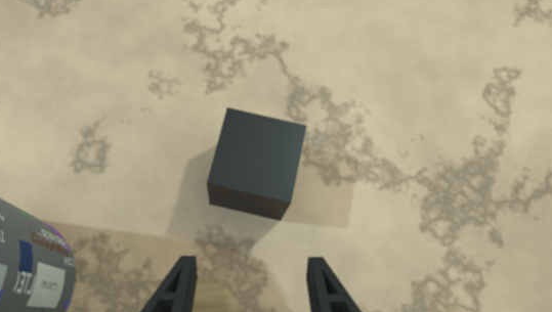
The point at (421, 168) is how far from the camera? It's 25.3 cm away.
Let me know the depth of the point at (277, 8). Maybe 28.1 cm.
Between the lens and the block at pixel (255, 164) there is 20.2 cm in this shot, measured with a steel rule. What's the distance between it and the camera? The answer is 20.2 cm.
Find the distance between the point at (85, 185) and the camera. Depth: 22.8 cm.
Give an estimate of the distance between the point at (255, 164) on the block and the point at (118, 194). 8 cm
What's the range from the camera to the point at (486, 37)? The camera is 29 cm from the point at (486, 37).
